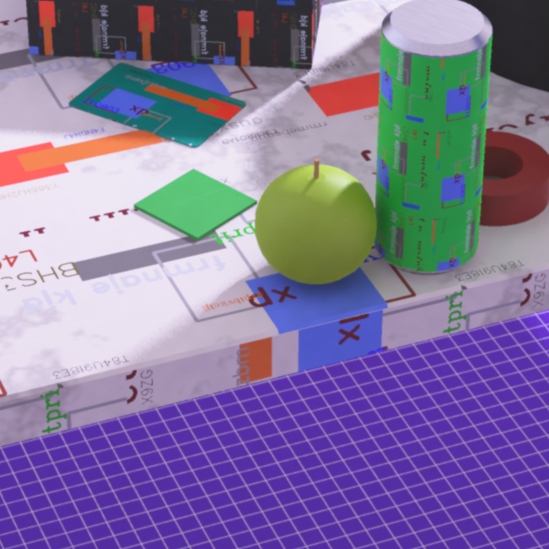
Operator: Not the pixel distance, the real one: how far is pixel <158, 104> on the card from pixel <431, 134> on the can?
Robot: 23.2 centimeters
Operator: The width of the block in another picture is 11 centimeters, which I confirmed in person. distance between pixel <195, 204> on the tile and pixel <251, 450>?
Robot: 105.4 centimeters
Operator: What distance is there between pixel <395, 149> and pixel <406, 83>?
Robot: 4 centimeters
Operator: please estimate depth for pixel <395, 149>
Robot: 116.5 centimeters
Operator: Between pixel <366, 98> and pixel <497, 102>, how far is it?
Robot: 7.4 centimeters
